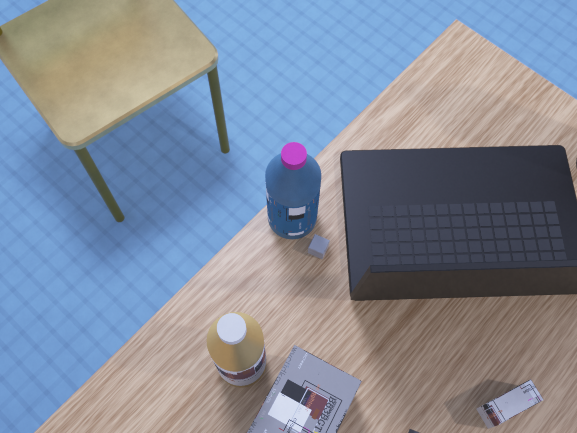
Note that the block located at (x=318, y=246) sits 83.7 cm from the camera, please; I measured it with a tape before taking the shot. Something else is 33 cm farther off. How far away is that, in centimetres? It works out to 116.7 cm.
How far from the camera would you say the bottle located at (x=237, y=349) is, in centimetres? 65.7 cm from the camera.
